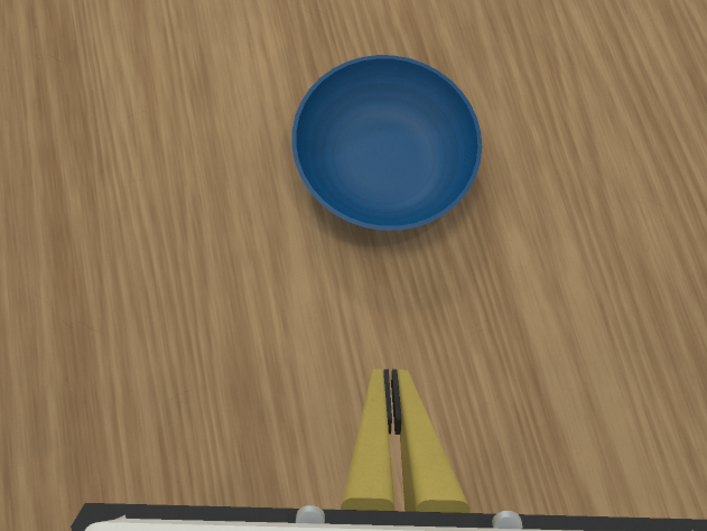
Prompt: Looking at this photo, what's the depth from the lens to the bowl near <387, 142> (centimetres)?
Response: 37.2 centimeters

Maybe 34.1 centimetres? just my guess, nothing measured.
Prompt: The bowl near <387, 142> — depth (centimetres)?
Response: 37.2 centimeters

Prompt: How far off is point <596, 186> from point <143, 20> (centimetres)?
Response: 36 centimeters

